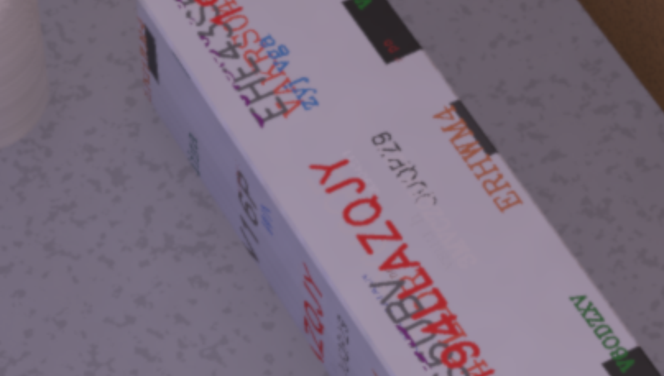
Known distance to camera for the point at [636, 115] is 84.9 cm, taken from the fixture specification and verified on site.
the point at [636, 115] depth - 84.9 cm
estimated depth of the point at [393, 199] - 77.8 cm
